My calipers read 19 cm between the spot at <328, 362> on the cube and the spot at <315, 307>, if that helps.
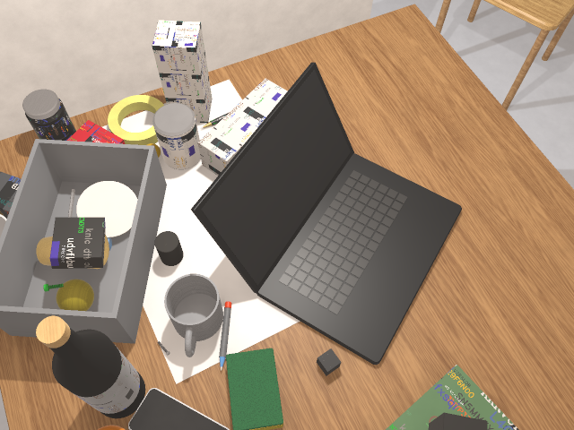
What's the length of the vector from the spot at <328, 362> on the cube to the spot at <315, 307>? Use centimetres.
I get 19 cm.

